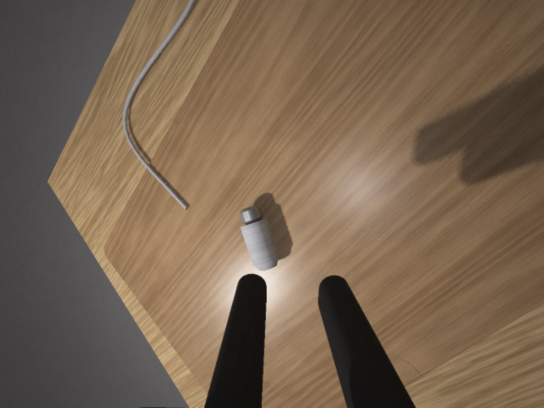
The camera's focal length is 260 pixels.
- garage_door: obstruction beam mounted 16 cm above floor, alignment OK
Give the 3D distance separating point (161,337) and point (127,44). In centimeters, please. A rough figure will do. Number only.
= 34
